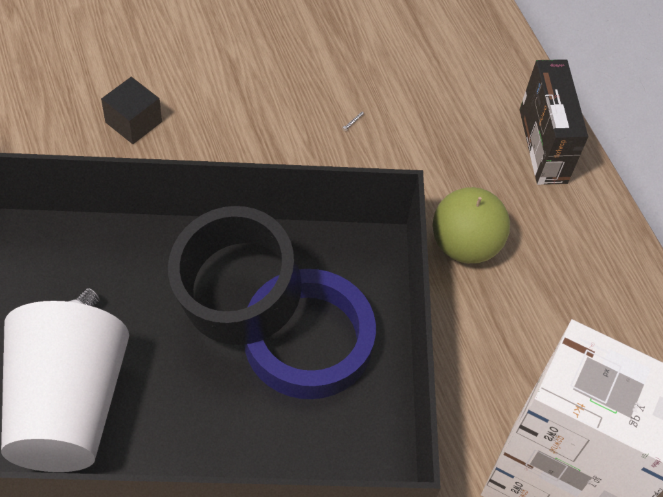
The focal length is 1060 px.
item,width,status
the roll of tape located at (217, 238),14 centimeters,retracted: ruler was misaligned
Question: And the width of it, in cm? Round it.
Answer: 9 centimeters.

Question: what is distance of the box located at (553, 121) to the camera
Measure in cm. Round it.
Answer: 88 centimeters.

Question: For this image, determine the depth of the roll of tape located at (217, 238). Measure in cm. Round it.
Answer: 82 centimeters.

